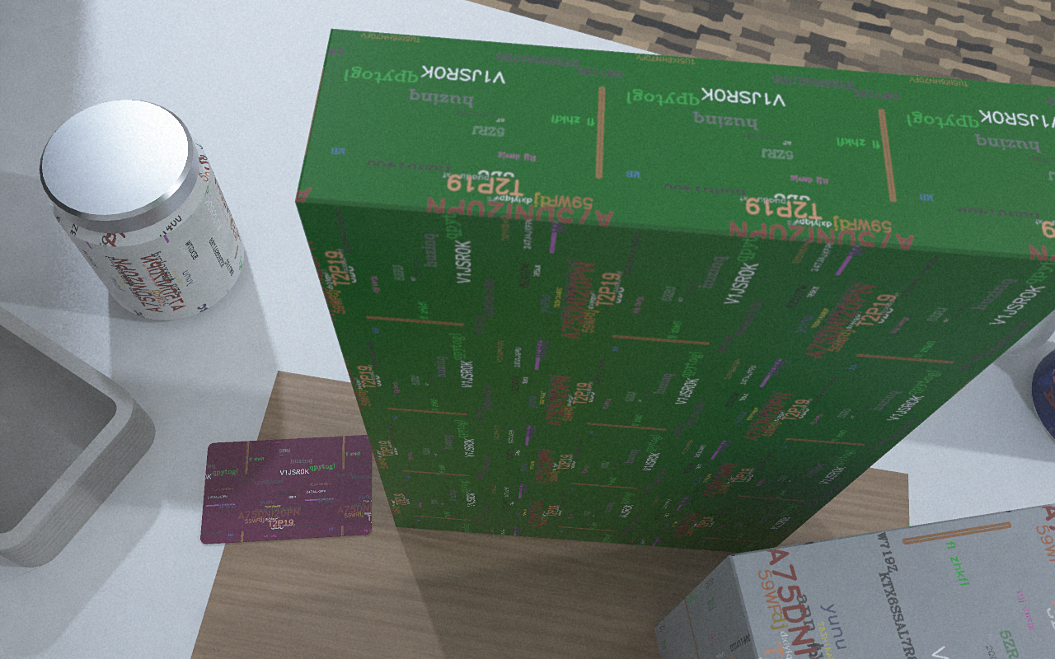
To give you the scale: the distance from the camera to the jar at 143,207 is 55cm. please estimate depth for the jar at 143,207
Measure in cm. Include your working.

Distance ≈ 55.0 cm, as given
So the depth is 55.0 cm.
